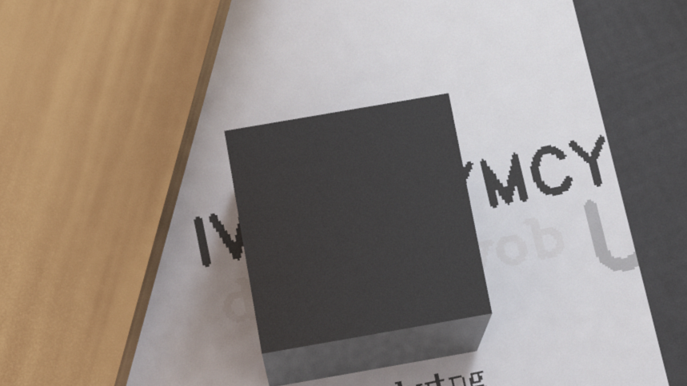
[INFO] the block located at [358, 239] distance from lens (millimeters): 320
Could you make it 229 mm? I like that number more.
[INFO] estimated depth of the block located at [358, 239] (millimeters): 320
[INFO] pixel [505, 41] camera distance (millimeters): 366
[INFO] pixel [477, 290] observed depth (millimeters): 318
